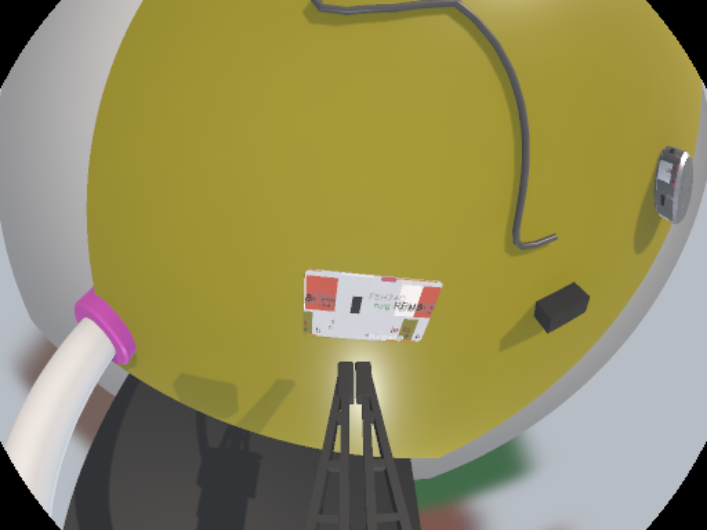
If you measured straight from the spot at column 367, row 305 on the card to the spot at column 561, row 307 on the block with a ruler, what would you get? 158 millimetres
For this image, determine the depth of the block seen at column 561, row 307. 145 millimetres
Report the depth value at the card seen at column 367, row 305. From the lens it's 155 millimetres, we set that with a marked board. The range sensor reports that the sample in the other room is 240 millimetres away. 155 millimetres
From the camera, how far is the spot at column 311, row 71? 89 millimetres
